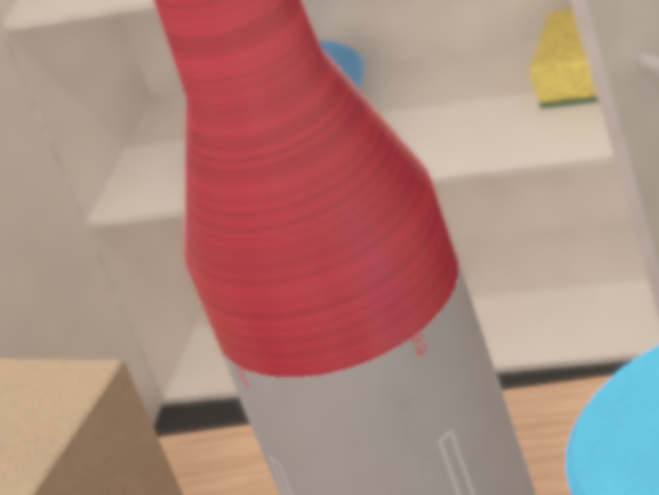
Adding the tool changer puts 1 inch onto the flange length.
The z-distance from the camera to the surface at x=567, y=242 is 82.8 inches.
